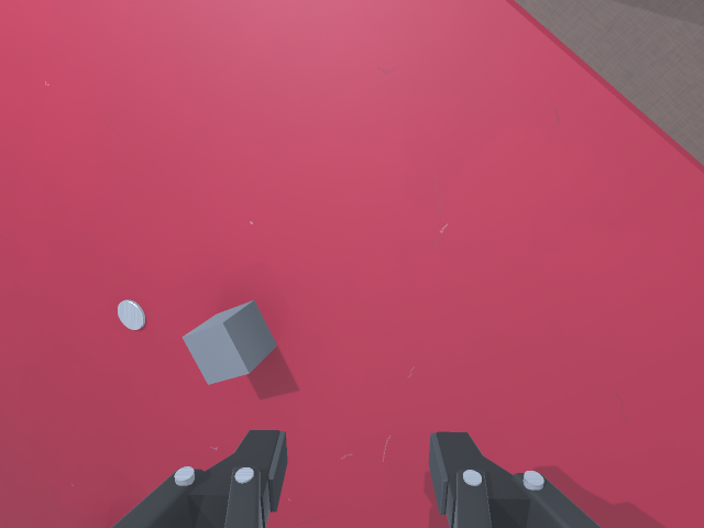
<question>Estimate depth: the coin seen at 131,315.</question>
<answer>9.2 inches</answer>
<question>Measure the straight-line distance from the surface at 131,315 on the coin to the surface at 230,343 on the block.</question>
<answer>3.5 inches</answer>
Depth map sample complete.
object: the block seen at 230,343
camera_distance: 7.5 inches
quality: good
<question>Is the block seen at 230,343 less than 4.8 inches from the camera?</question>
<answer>no</answer>
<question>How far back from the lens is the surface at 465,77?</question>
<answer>5.9 inches</answer>
